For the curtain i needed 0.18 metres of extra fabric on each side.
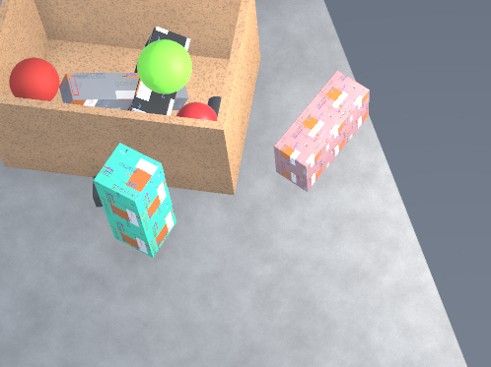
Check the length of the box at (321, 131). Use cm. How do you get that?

Depth ≈ 212.5 cm
Opposite edges: (284, 176), (359, 84)
Size in pixels = sqrt((359 - 284)^2 + (176 - 84)^2) = 119 px
Focal length ≈ 1340 px
Real size = depth * size in pixels / focal length = 212.5 * 119 / 1340 = 18.9 cm
